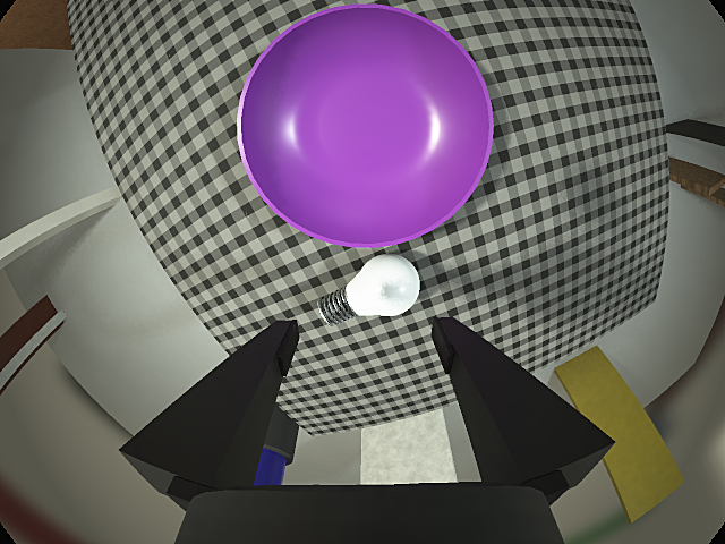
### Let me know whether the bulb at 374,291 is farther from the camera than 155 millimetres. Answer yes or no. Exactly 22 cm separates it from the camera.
yes

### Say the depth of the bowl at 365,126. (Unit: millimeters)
202 millimetres

